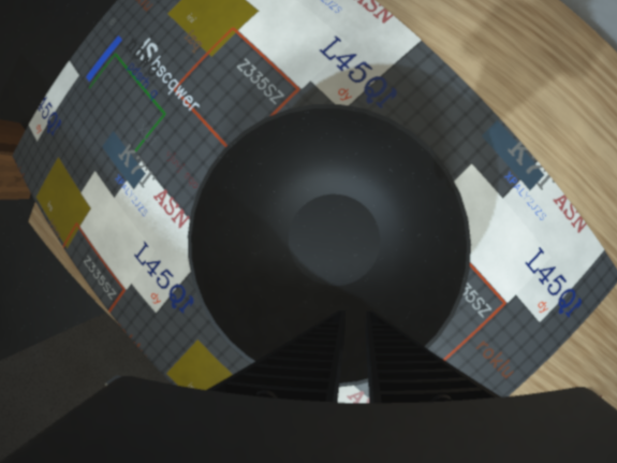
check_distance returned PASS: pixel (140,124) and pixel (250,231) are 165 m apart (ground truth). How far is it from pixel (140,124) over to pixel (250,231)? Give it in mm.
It looks closer to 165 mm, so I'd double-check that 165 m.

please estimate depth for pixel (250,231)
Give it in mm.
About 299 mm

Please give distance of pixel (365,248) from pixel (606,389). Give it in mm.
About 316 mm

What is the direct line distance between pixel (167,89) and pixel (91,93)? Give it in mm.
About 107 mm

